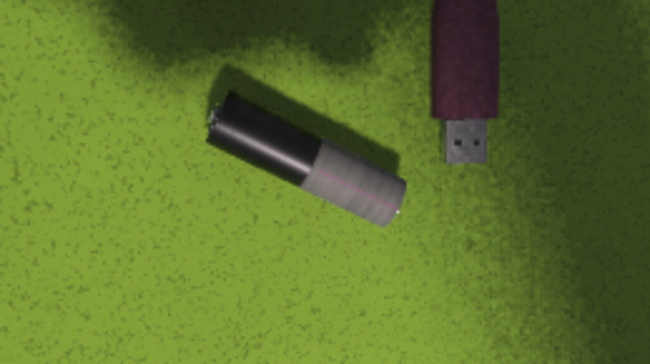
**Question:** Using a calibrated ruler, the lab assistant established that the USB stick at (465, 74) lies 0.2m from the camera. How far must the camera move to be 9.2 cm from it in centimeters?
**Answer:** 10.8

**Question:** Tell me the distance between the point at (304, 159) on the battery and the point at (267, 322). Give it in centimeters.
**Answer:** 4.9

